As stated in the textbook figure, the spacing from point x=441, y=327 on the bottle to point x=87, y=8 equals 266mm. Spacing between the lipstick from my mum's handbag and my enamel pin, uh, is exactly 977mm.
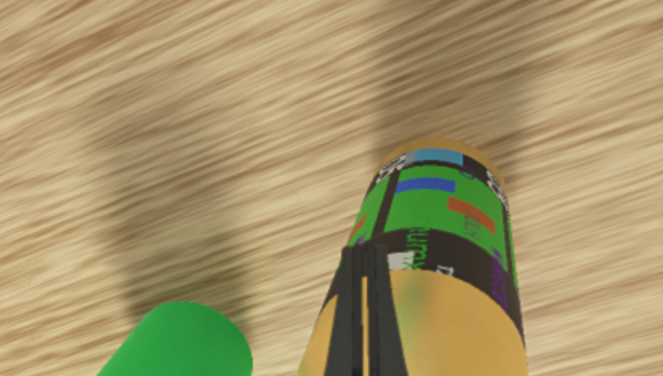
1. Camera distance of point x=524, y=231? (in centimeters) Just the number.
34.7
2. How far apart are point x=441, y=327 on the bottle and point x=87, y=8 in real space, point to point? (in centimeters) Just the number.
26.6
